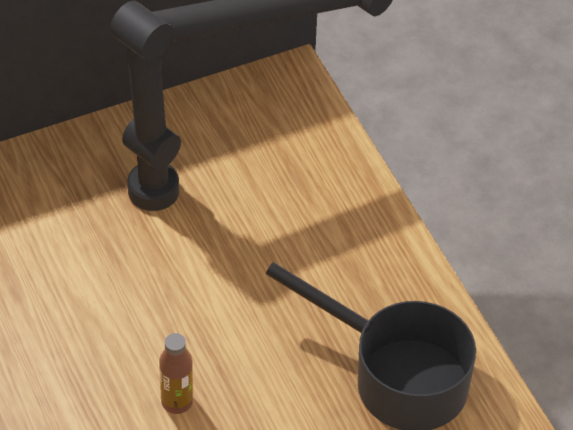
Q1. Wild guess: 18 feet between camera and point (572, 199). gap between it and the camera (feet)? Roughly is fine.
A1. ~14 feet

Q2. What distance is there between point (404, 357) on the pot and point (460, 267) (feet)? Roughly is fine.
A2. ~3 feet

